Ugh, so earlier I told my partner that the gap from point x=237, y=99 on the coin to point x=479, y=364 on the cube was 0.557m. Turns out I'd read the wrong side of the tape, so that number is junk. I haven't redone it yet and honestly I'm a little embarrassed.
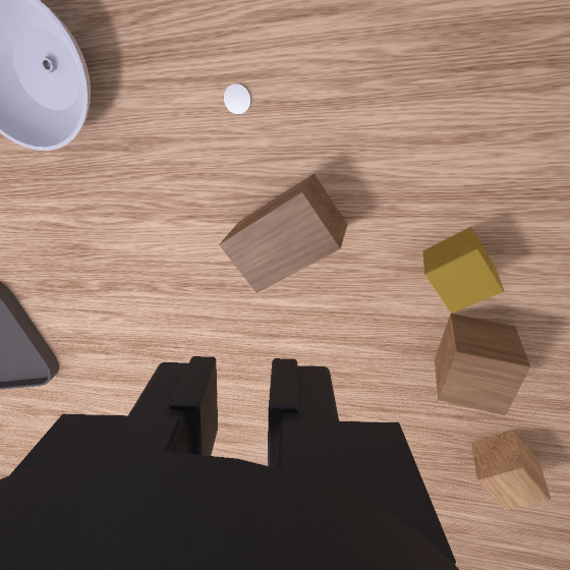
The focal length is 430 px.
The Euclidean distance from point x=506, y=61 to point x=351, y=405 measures 0.331m.
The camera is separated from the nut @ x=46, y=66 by 0.334m.
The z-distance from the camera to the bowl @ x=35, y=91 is 0.35m.
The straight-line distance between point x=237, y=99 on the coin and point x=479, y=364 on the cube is 0.271m.
